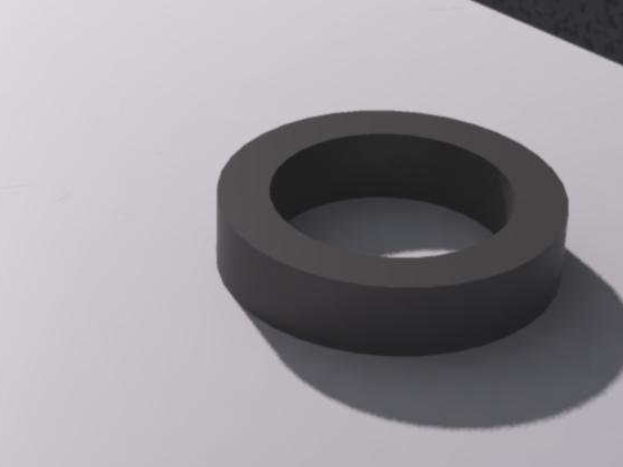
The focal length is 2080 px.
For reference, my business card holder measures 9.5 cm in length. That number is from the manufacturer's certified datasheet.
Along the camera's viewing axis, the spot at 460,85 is 76 cm out.
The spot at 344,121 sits 68 cm from the camera.
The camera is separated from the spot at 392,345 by 61 cm.
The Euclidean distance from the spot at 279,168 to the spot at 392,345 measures 8 cm.
